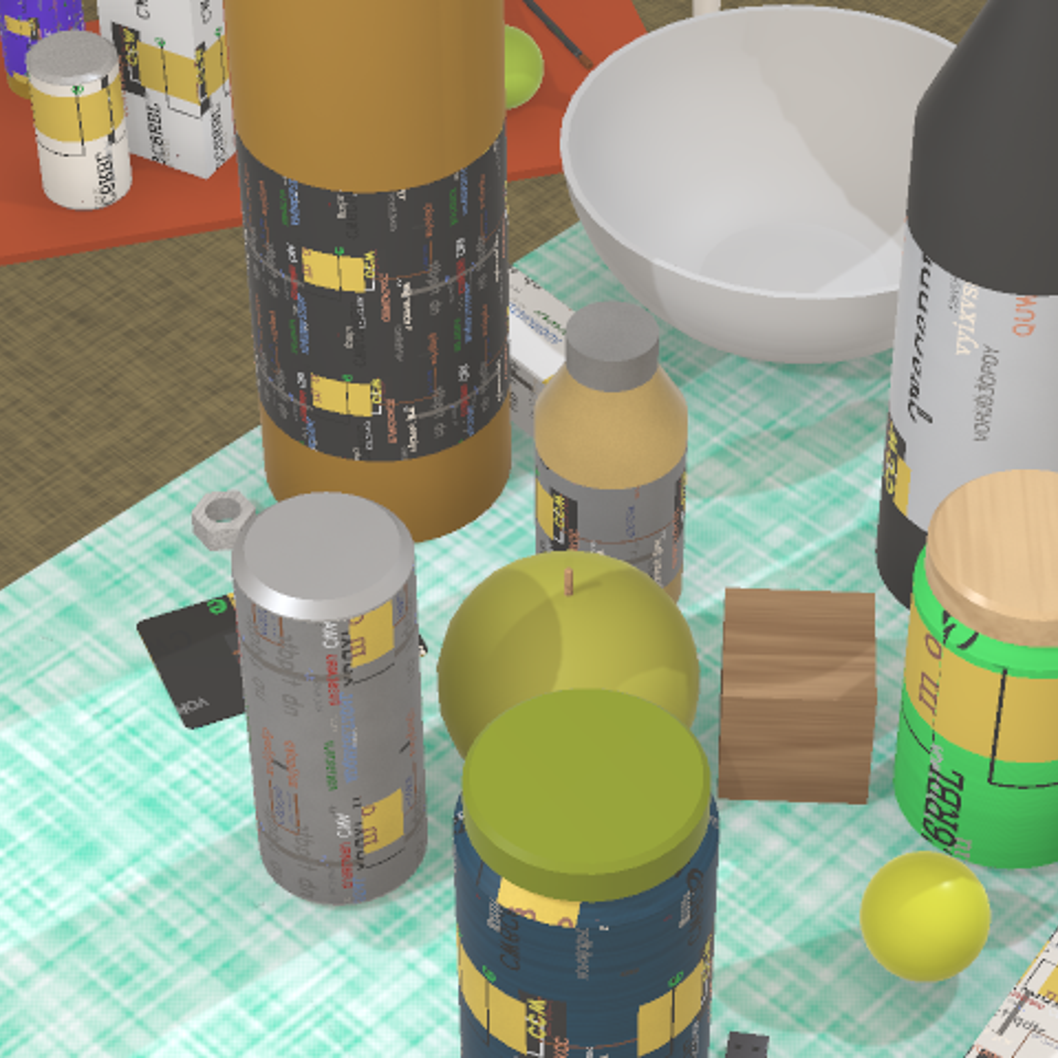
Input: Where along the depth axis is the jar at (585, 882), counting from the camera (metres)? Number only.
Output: 0.837
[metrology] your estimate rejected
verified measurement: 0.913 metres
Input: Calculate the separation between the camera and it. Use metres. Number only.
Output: 0.913
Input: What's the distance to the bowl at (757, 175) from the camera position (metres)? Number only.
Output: 1.382
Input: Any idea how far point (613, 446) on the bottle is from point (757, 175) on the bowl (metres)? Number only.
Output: 0.275
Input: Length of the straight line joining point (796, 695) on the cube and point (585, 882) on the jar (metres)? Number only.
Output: 0.212
